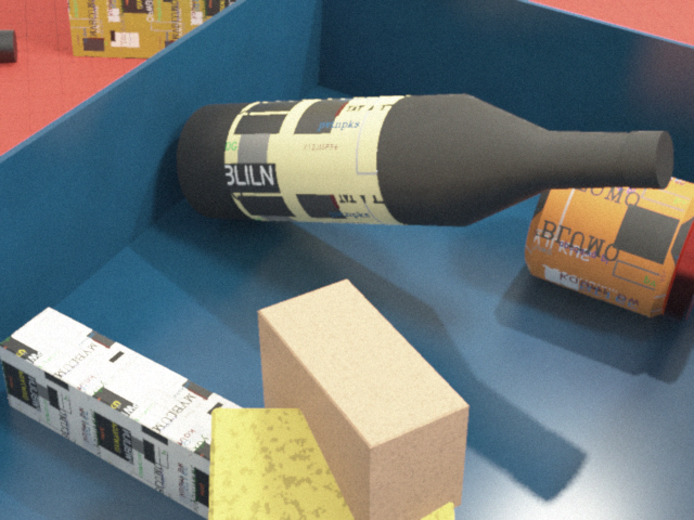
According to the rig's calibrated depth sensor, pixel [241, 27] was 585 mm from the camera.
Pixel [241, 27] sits 585 mm from the camera.
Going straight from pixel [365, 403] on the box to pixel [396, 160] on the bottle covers 158 mm.
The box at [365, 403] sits 347 mm from the camera.
